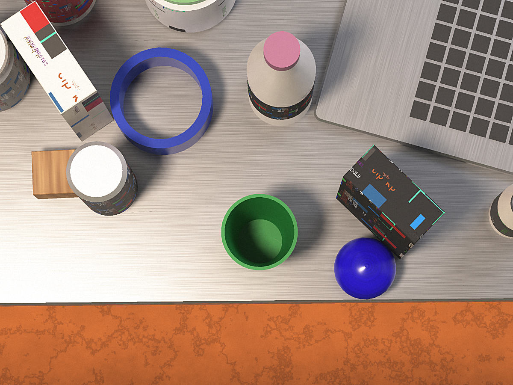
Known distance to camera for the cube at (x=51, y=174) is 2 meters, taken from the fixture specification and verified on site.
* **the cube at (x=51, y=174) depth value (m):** 2
